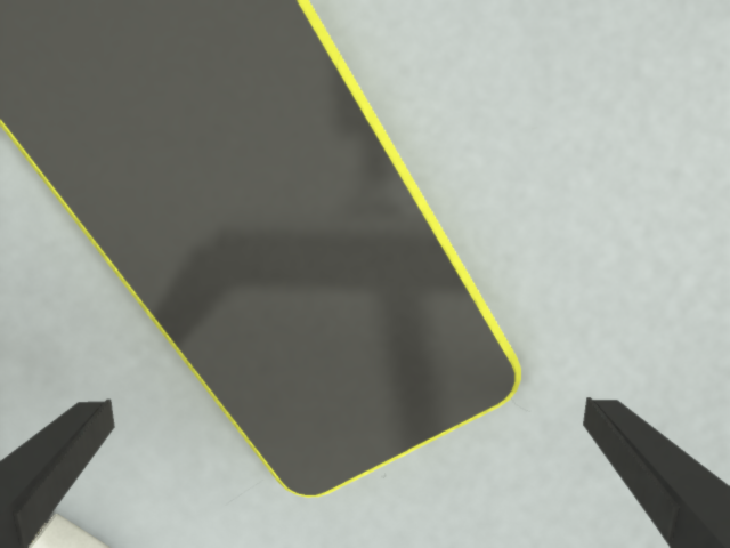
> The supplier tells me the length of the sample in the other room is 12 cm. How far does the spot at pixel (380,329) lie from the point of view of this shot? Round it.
Around 13 cm.
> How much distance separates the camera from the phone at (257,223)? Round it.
Around 13 cm.
